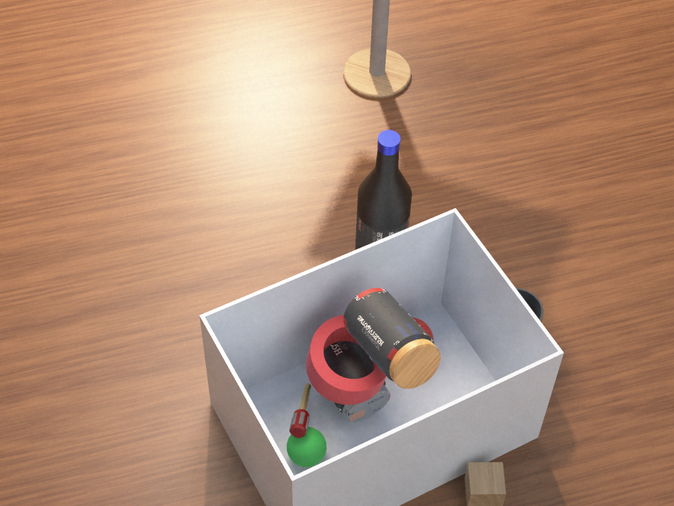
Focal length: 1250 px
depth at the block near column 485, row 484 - 1.64 m.
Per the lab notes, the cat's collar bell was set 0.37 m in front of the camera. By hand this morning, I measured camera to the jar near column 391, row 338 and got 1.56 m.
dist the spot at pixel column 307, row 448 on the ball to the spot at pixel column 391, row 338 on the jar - 0.21 m.
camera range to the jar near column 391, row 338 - 1.56 m.
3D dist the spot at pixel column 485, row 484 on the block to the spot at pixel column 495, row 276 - 0.27 m.
